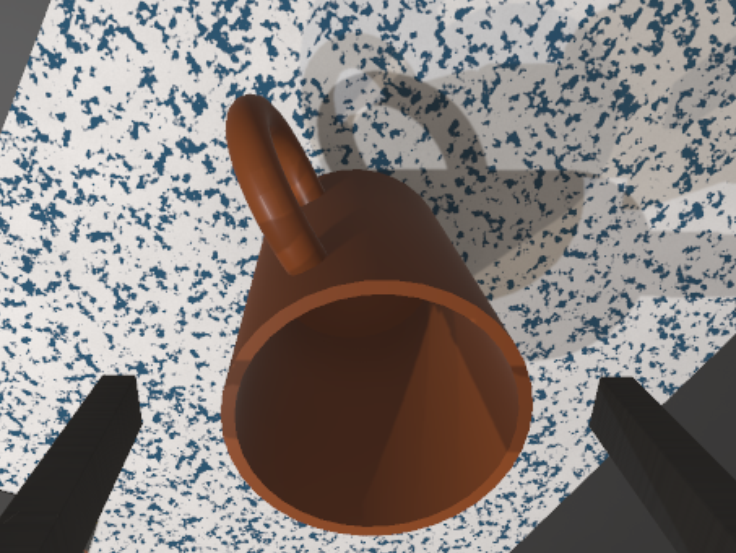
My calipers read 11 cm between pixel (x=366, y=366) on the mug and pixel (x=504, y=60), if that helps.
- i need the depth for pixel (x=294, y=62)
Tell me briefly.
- 18 cm from the camera.
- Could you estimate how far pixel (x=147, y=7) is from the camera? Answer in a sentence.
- It's 17 cm away.
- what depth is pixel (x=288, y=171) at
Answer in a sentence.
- It's 17 cm away.
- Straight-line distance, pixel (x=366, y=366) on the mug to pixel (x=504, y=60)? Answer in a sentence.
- No need to estimate: it's 11 cm.
